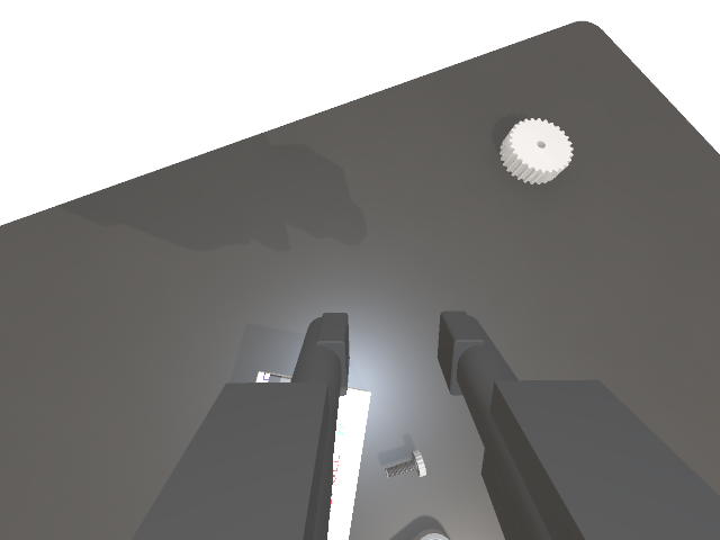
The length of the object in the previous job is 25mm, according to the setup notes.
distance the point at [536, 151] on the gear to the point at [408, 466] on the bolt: 219mm.
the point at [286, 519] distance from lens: 48mm.
